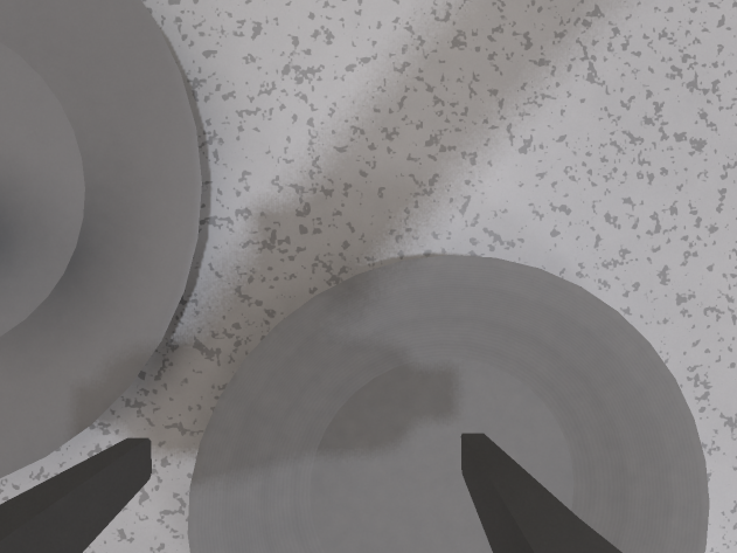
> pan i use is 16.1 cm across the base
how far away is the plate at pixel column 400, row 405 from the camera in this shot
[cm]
It's roughly 18.4 cm from the lens.
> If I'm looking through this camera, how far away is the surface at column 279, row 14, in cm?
Roughly 18 cm.
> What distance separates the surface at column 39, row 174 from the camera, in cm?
It's 17.5 cm away.
